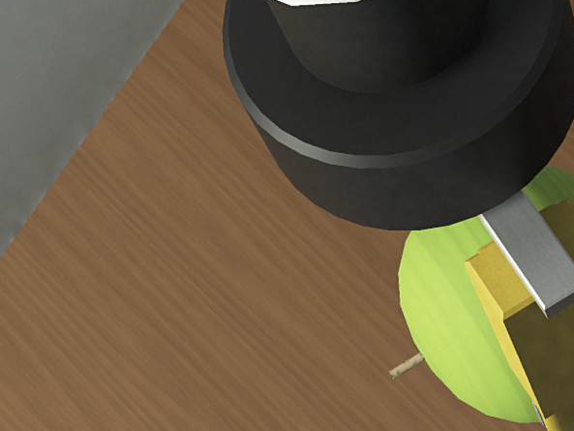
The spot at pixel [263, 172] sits 176.9 centimetres from the camera.
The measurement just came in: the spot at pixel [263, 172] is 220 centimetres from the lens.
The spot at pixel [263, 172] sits 220 centimetres from the camera.
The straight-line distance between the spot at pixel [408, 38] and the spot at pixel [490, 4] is 3.7 centimetres.
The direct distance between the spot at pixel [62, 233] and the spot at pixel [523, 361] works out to 160.5 centimetres.
